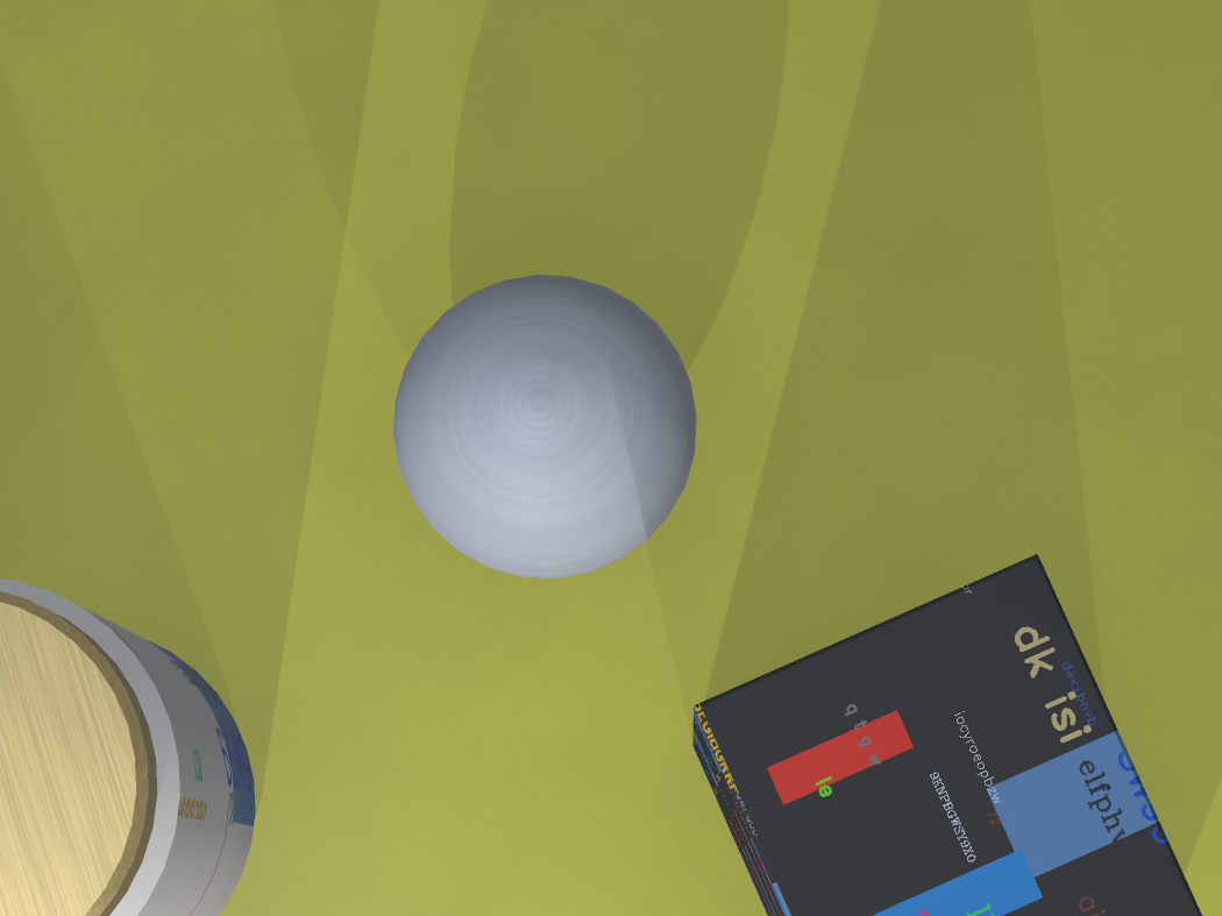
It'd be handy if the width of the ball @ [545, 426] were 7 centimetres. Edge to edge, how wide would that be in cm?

6.5cm.

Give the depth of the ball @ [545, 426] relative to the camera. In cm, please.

74.2cm.

